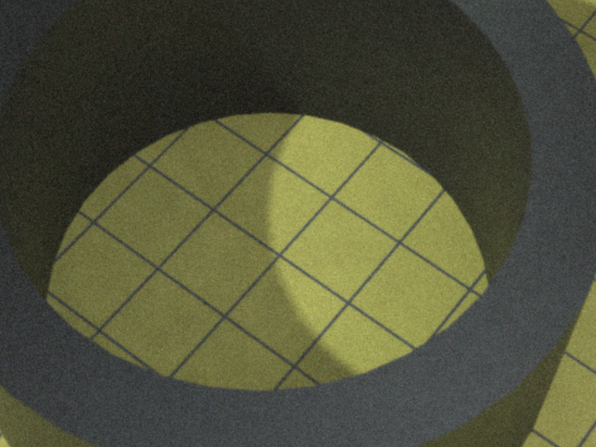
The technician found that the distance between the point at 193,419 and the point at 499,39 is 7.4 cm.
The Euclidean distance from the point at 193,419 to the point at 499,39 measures 7.4 cm.
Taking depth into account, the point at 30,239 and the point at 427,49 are 7.1 cm apart.
